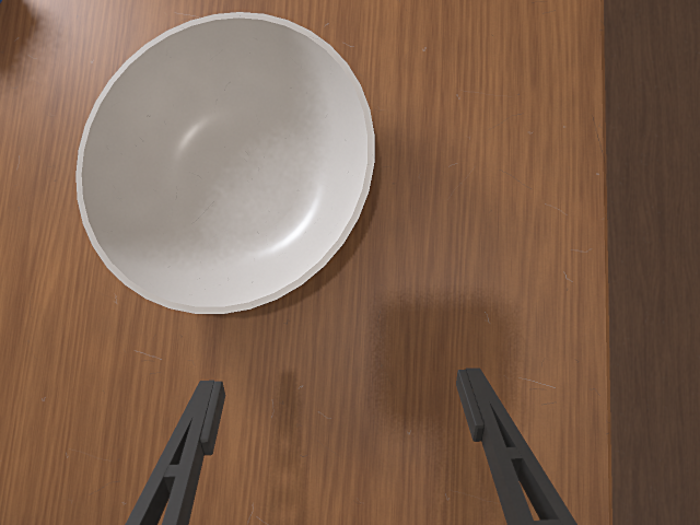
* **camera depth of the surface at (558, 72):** 10 inches
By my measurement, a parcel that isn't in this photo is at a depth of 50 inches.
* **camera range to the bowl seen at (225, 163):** 10 inches
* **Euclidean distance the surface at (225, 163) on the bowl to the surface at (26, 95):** 5 inches
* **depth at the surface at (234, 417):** 10 inches
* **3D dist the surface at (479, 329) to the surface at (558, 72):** 5 inches
